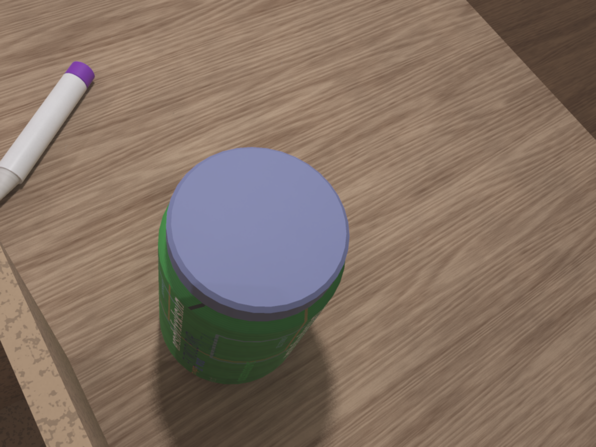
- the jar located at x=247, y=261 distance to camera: 0.239 m
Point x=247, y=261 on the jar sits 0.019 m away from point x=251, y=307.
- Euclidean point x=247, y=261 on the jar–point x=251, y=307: 0.019 m
